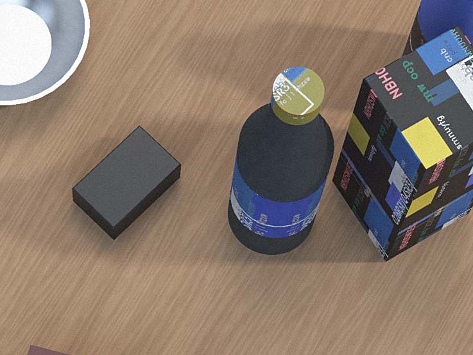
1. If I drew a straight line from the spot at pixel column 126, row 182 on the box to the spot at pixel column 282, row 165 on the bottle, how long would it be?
roughly 0.17 meters
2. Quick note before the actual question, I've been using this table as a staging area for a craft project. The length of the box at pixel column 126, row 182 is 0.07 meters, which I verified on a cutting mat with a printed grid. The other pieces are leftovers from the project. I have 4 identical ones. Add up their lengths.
0.28 meters
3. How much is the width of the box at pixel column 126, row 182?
roughly 0.05 meters
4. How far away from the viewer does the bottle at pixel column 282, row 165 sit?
roughly 1.24 meters
